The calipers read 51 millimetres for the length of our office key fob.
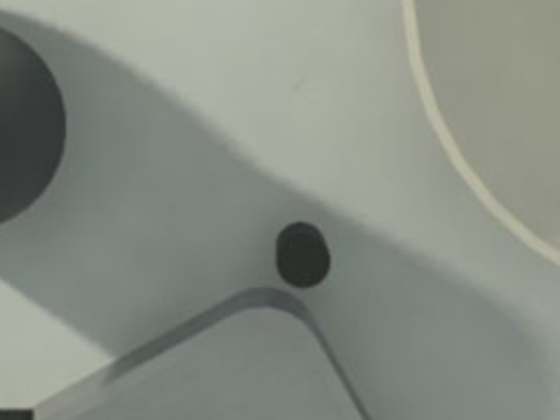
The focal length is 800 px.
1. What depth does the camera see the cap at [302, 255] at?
236 millimetres
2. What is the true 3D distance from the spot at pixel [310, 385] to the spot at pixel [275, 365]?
13 millimetres
